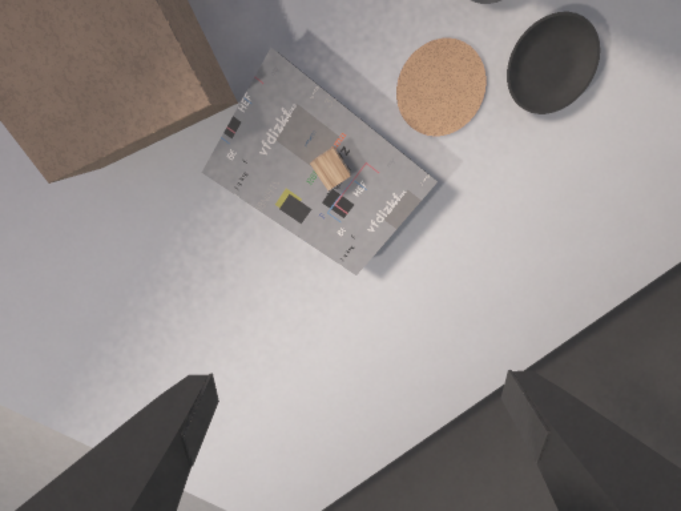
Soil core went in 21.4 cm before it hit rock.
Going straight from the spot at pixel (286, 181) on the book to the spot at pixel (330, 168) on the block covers 5.7 cm.
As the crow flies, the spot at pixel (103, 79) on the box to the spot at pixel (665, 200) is 62.7 cm.
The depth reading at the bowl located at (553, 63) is 35.4 cm.
